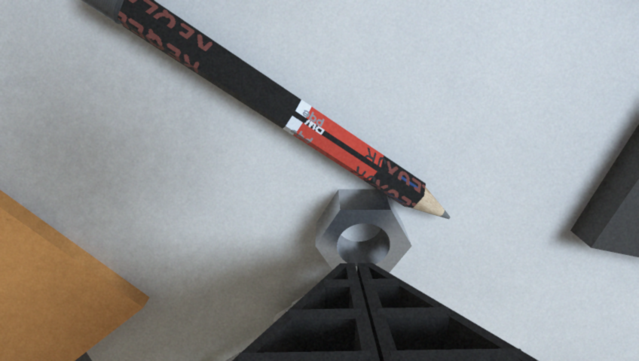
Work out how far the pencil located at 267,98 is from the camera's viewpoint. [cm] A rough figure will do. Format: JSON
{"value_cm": 9}
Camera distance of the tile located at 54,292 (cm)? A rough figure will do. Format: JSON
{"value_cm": 12}
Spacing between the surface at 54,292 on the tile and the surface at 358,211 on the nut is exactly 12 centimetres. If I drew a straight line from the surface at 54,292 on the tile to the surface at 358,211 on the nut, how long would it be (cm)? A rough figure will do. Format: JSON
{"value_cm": 12}
